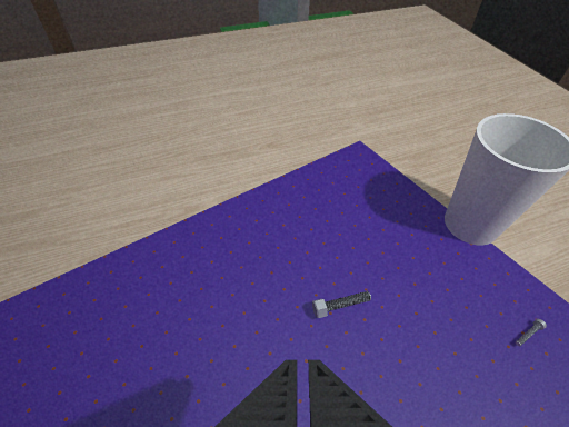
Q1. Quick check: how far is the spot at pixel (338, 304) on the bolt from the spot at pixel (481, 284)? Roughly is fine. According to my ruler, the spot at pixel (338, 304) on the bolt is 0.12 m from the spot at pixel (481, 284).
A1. 0.12 m

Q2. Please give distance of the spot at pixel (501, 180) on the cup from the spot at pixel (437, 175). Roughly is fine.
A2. 0.12 m

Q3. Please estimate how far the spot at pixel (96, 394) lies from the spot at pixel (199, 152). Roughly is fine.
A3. 0.24 m

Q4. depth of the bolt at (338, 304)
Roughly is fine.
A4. 0.26 m

